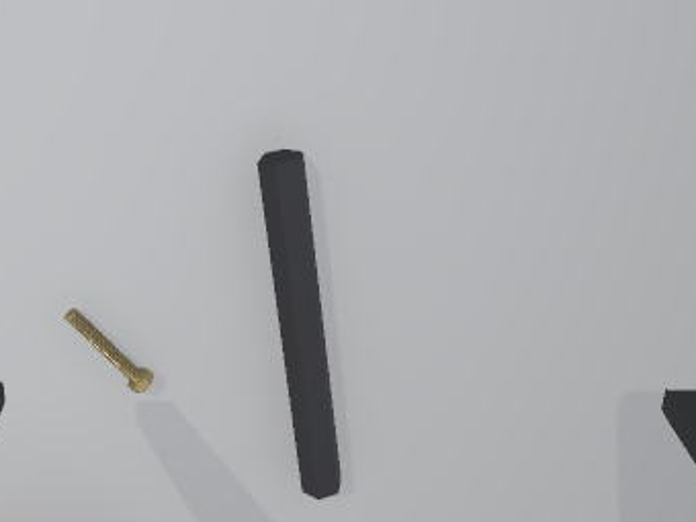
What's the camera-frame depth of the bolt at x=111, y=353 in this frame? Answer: 164mm
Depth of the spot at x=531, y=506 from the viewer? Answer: 232mm
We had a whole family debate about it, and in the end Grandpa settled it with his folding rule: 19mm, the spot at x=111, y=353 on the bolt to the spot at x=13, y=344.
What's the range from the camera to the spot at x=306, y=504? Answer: 202mm
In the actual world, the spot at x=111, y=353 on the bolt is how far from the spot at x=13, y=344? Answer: 19mm
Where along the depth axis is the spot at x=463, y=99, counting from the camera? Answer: 179mm
